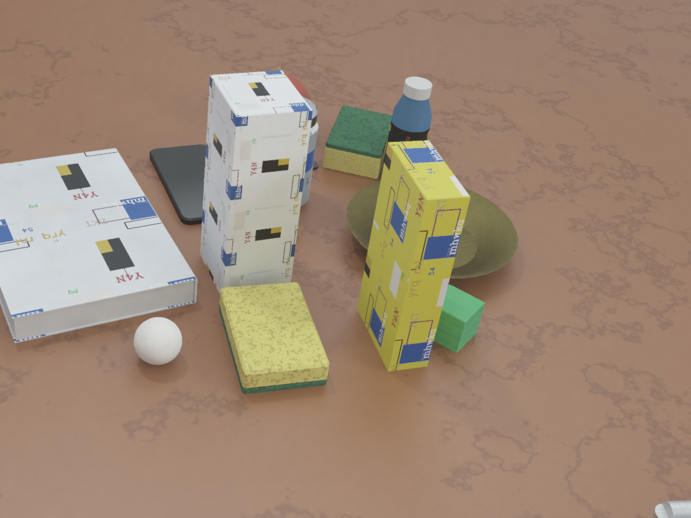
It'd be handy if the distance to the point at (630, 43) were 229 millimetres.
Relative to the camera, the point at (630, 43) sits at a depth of 1526 millimetres.
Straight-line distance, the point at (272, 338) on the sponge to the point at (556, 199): 449 millimetres.
